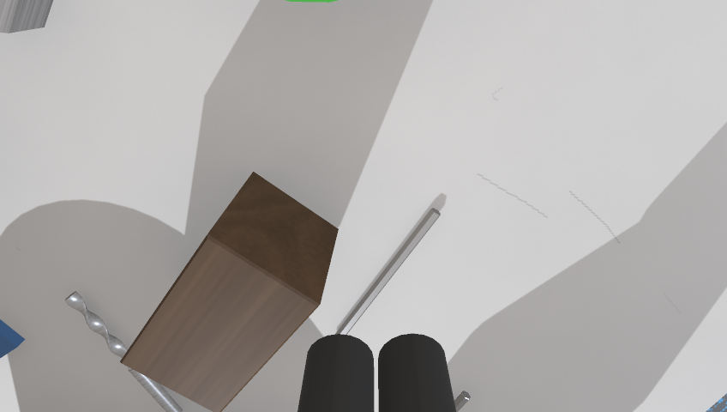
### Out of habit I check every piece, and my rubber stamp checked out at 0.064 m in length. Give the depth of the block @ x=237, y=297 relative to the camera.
0.119 m from the camera.

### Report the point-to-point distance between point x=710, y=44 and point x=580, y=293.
I'd say 0.083 m.

